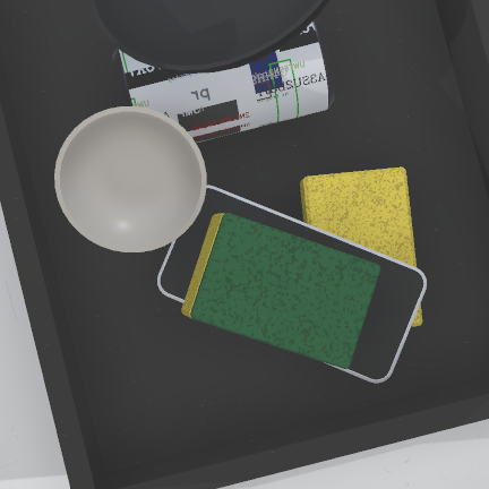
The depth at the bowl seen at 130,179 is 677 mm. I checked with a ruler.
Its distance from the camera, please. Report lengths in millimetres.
677 mm
